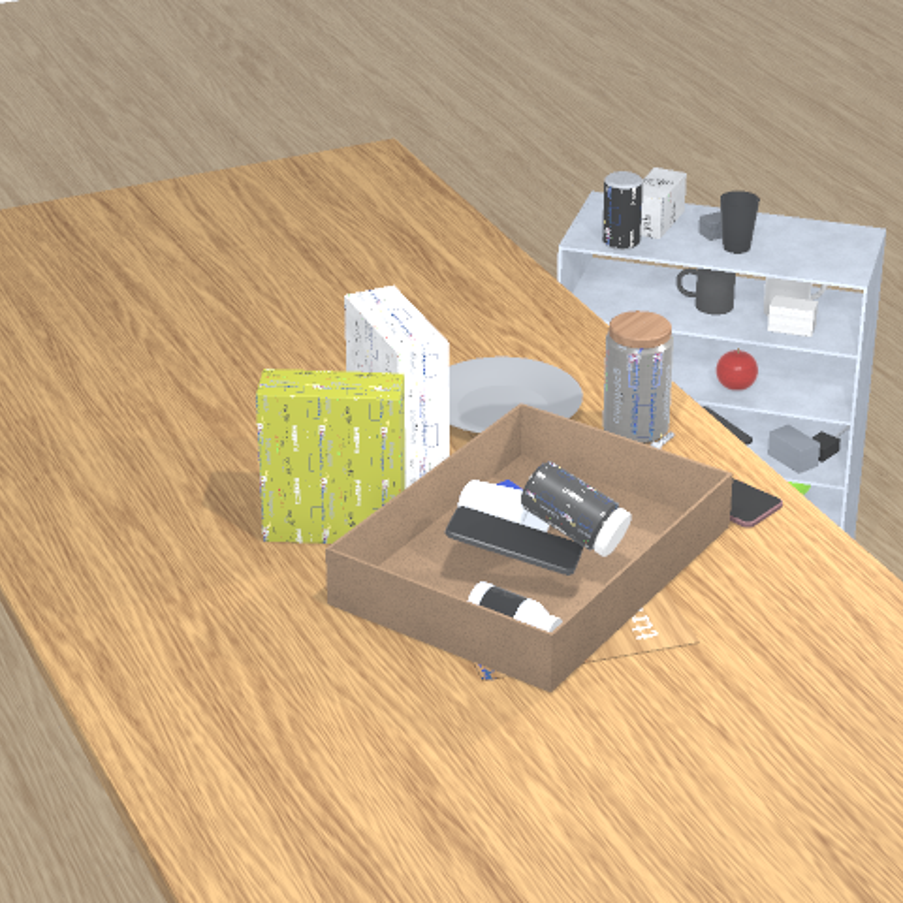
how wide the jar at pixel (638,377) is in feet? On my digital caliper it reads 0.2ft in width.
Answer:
0.2ft
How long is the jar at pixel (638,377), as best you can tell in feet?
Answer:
roughly 0.4ft
